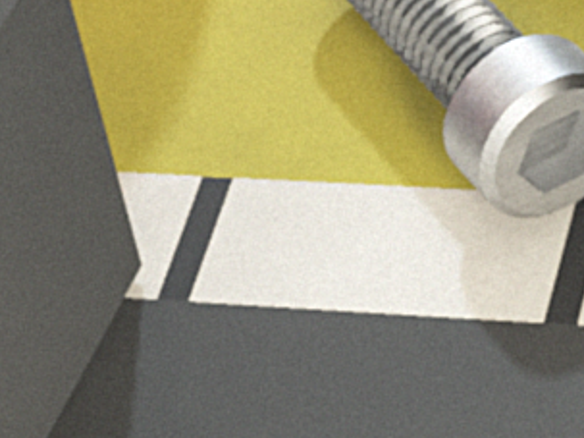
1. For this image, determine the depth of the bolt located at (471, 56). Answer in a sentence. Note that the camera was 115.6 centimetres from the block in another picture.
Its depth is about 39.8 centimetres.
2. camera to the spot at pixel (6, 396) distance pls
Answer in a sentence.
Its depth is about 37.4 centimetres.
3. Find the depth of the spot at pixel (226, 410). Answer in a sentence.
The camera is 38.5 centimetres from the spot at pixel (226, 410).
